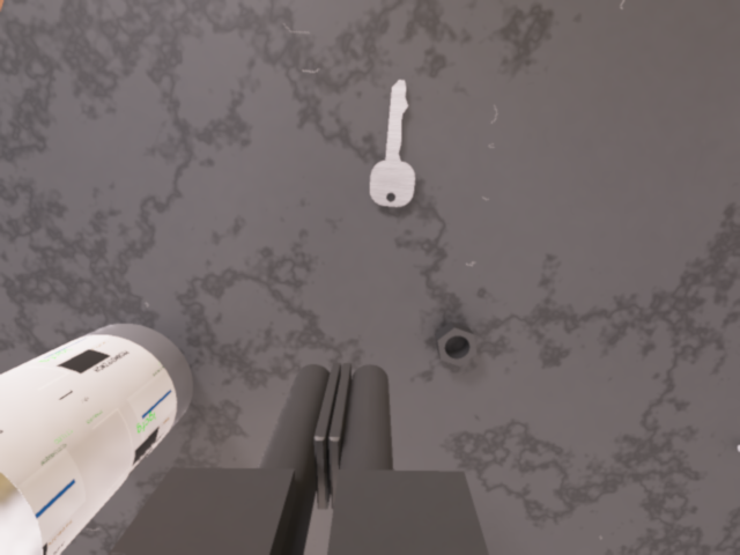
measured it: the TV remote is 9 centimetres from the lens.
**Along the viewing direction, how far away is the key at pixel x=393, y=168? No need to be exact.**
15 centimetres

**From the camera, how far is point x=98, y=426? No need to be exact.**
12 centimetres

